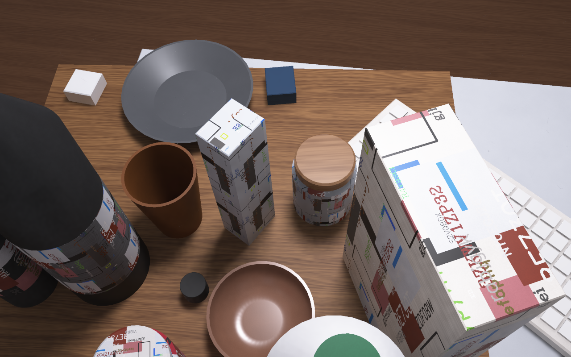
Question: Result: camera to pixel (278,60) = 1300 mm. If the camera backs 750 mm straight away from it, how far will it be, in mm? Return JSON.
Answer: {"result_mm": 2050}

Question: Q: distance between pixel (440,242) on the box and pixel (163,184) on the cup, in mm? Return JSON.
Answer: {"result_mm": 298}

